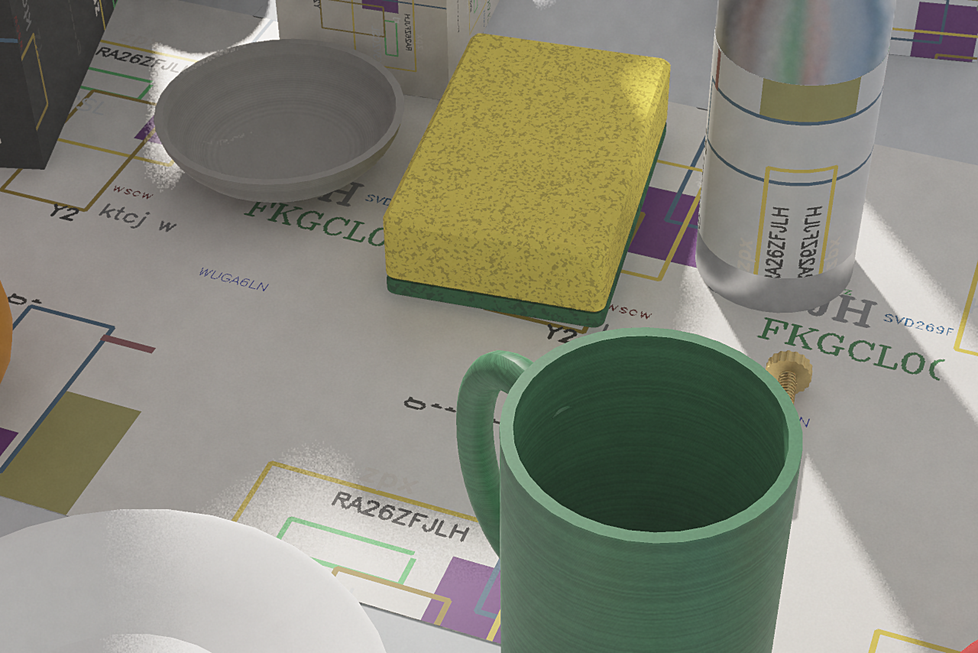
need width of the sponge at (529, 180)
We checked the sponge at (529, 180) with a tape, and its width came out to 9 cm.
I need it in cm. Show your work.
True span ≈ 9.0 cm (given)
No estimate is needed, so the answer is 9.0 cm.
